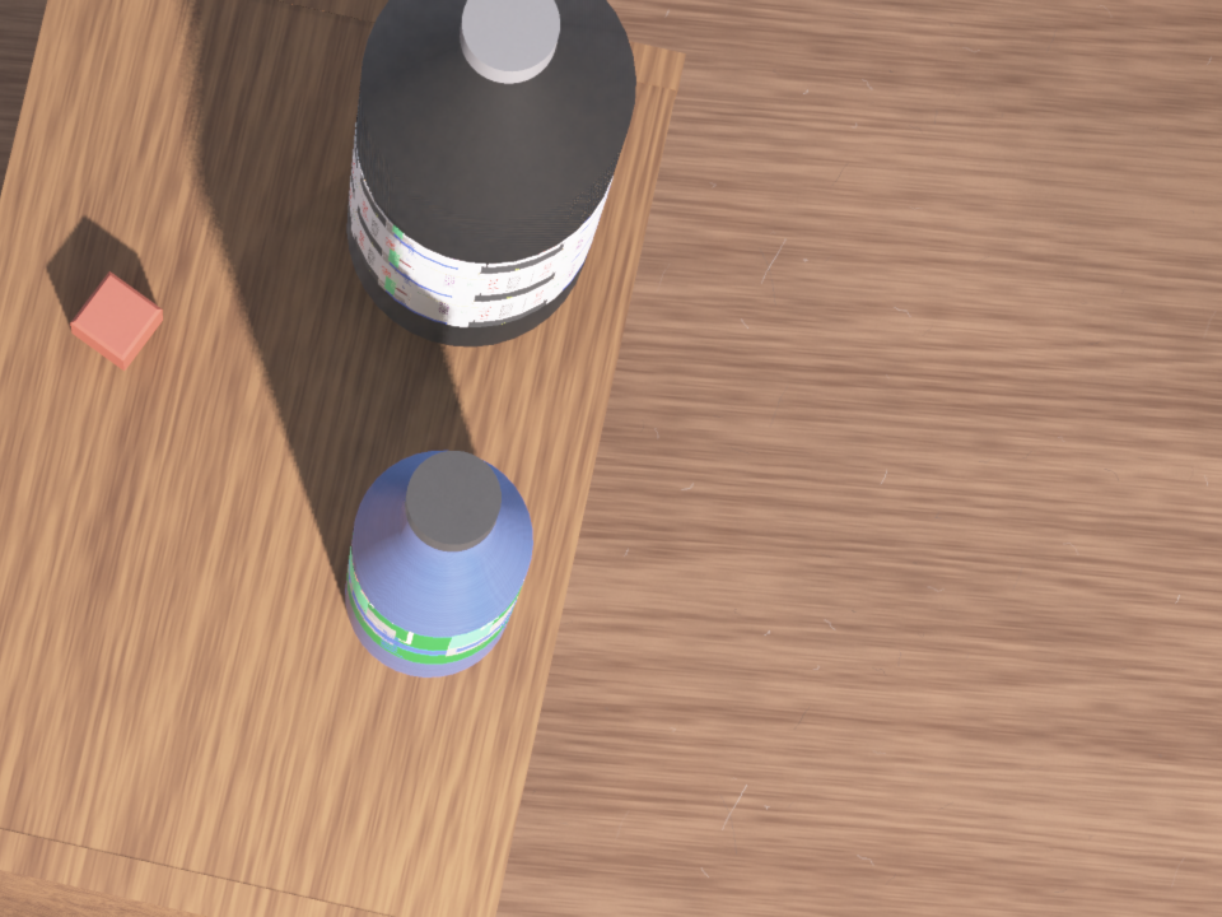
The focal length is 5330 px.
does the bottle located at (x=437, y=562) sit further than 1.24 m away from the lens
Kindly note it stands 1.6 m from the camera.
yes
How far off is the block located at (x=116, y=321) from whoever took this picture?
~1.77 m
